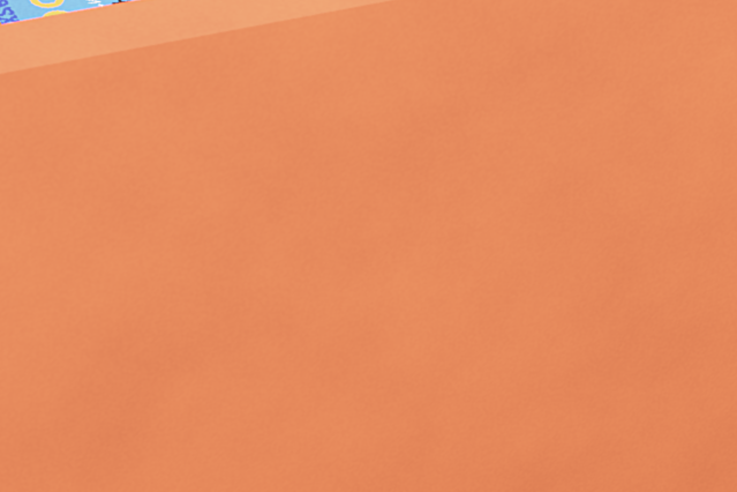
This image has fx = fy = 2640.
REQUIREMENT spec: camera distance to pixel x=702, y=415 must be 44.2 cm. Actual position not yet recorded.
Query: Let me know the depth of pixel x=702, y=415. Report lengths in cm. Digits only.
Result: 54.3
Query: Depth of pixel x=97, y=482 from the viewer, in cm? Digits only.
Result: 47.9
